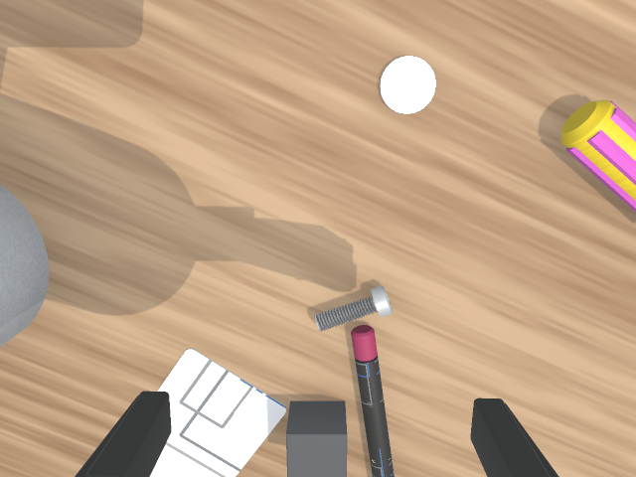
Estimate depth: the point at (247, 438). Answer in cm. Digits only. 23.5
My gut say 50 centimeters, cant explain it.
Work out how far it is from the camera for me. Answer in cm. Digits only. 23.5
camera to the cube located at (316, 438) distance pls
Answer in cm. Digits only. 20.6
